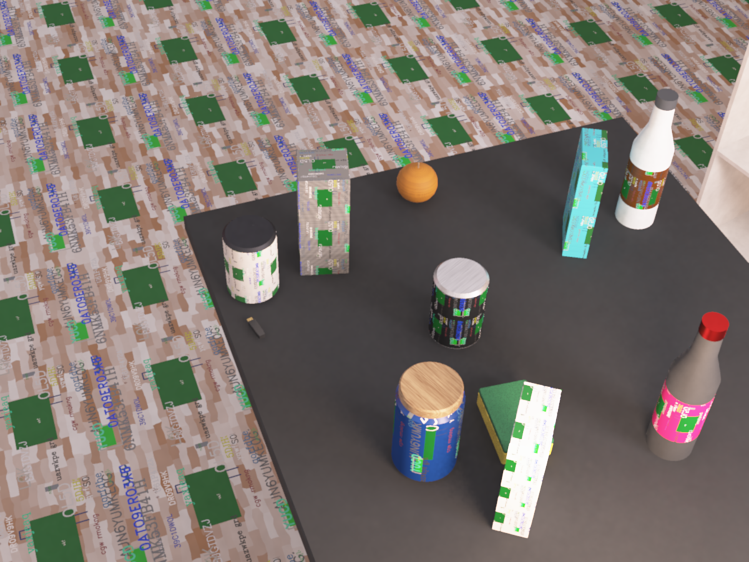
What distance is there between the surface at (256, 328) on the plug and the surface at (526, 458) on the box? 47.2 centimetres
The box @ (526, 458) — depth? 116.6 centimetres
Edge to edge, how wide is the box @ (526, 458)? 4.2 centimetres
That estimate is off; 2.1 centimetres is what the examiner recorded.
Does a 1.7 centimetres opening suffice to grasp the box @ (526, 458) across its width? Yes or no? no
